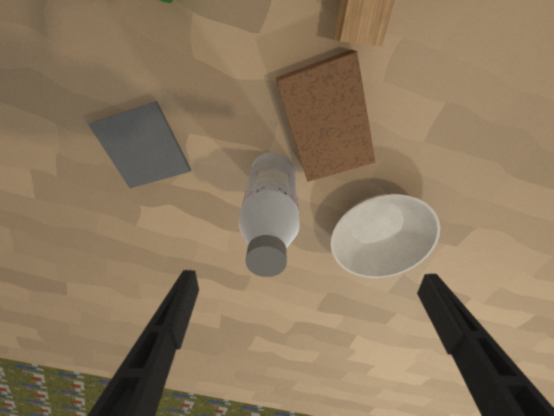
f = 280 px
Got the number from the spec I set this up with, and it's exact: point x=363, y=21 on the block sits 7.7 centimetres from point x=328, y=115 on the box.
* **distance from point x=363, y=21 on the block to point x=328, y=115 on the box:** 7.7 centimetres
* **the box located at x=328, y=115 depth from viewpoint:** 26.6 centimetres
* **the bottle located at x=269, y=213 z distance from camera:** 21.9 centimetres
